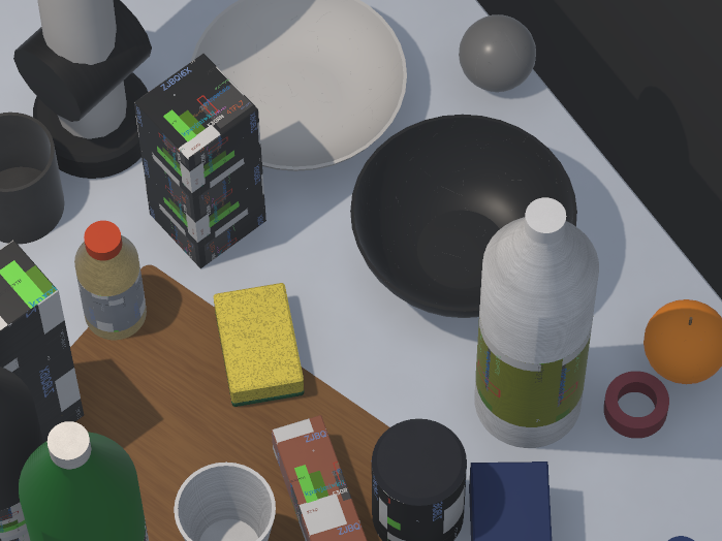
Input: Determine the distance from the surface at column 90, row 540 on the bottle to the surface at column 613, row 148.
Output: 1.02 metres
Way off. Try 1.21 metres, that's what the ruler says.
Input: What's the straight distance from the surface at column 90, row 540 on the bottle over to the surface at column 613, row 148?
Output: 1.21 metres
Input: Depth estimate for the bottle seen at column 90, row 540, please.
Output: 2.58 metres
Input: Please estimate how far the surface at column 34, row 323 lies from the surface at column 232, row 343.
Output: 0.28 metres
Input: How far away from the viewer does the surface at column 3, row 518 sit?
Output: 2.71 metres
